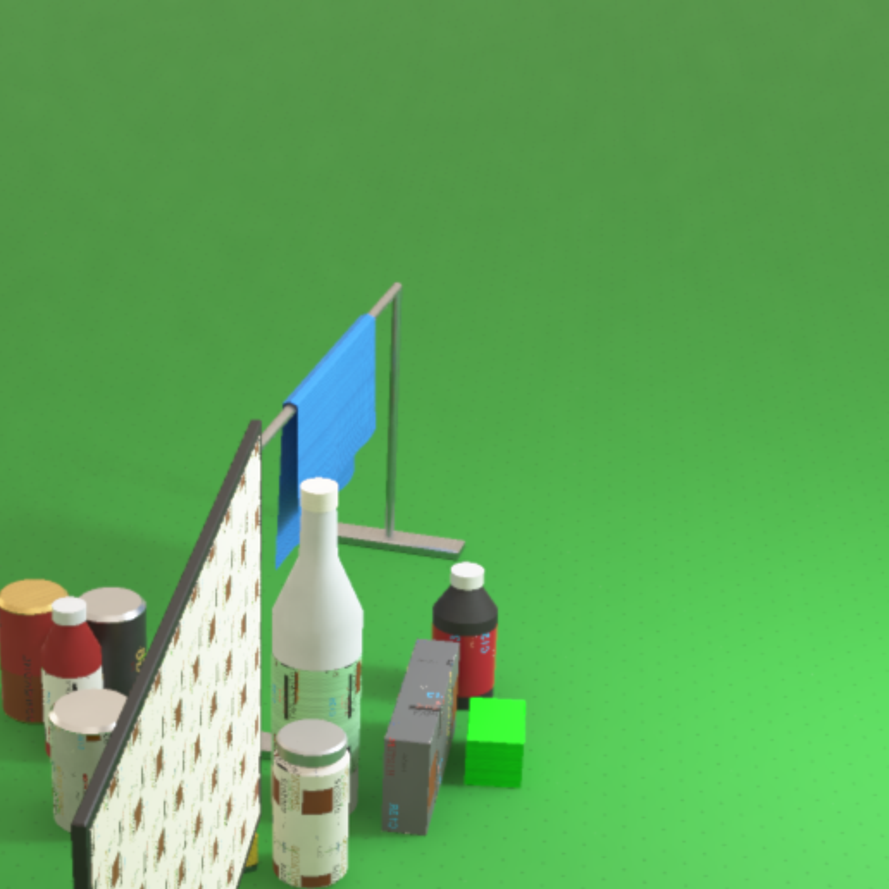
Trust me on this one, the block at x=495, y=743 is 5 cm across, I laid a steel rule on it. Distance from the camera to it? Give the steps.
True span = 5.0 cm (from the question)
Endpoints: (468, 741), (523, 744)
Span in pixels = √((523 - 468)² + (744 - 741)²) = 55 px
Focal length ≈ 2260 px
Distance from the camera = focal length × true span / span in pixels = 2260 × 5.0 / 55 = 205.5 cm
